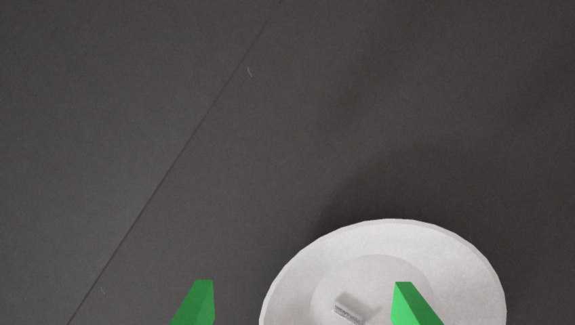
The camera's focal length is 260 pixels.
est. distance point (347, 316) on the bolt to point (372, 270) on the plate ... 3.8 centimetres
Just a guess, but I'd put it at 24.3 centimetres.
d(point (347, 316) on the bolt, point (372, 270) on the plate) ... 3.8 centimetres
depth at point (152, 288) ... 18.9 centimetres
